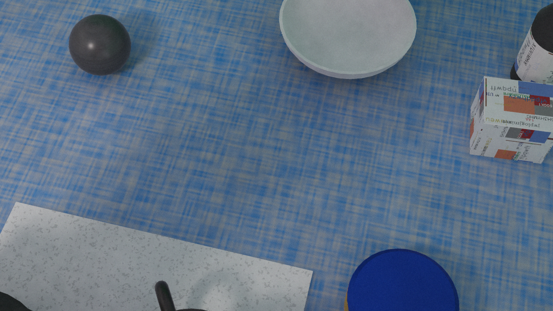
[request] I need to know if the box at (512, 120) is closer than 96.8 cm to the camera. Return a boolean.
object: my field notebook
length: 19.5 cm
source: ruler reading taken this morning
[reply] True.
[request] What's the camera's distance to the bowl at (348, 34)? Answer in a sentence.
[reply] The range from the camera to the bowl at (348, 34) is 73.1 cm.
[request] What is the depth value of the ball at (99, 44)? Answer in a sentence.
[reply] The camera sees the ball at (99, 44) at a depth of 66.1 cm.
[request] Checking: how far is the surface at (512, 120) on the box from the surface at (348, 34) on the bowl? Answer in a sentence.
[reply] The distance from the surface at (512, 120) on the box to the surface at (348, 34) on the bowl is 19 cm.
